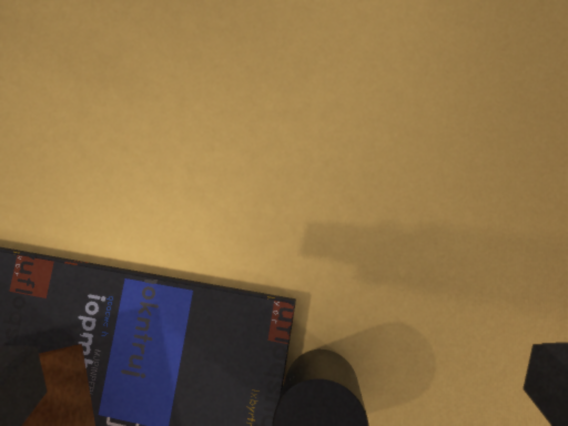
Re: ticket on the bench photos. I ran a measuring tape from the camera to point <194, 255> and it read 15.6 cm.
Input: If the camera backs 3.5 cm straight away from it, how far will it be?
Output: That comes to 19.1 cm.
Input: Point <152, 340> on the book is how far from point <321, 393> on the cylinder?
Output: It comes to 6.7 cm.
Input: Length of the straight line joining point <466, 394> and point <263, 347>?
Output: Straight line: 7.3 cm.
